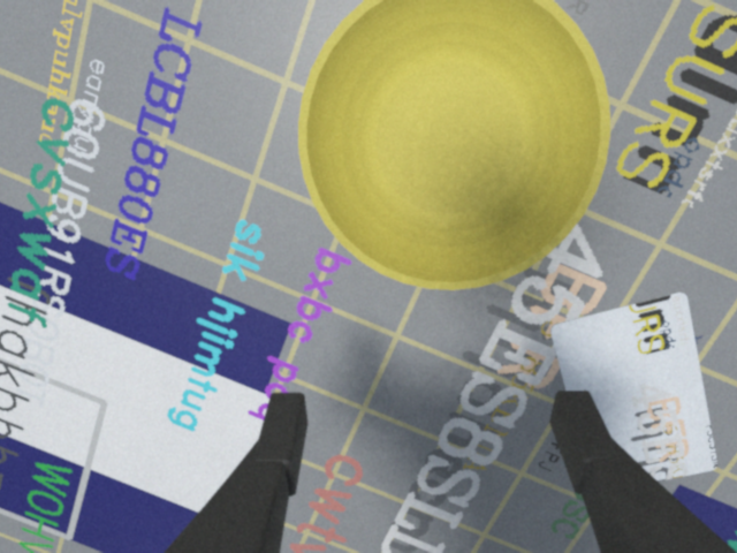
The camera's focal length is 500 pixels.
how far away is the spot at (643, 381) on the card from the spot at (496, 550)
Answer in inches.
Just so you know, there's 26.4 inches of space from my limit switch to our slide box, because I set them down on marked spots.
4.3
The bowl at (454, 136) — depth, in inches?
7.3
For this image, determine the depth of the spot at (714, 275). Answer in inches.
7.5
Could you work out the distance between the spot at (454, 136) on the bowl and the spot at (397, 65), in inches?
1.3
